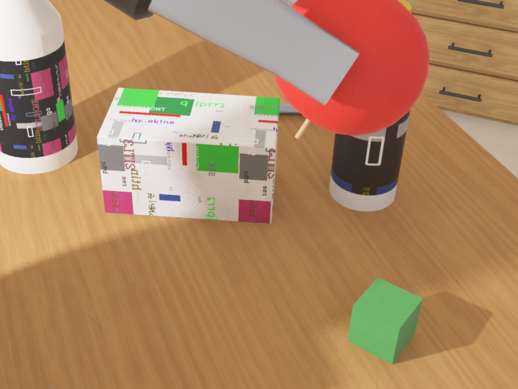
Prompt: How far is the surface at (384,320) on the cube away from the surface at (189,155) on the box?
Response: 17.8 cm

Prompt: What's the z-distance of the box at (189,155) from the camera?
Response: 52.6 cm

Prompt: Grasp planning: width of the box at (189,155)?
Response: 12.3 cm

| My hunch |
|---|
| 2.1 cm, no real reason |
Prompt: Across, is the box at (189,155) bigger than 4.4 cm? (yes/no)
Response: Yes

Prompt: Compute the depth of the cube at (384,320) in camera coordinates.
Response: 44.2 cm

